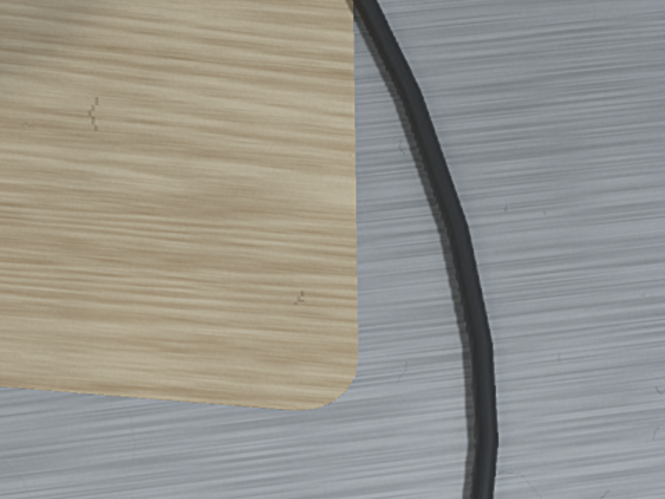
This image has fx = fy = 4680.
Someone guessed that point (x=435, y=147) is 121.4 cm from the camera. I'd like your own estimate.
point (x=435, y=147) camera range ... 105.9 cm
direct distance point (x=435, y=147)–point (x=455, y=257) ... 2.8 cm
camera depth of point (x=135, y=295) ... 103.1 cm
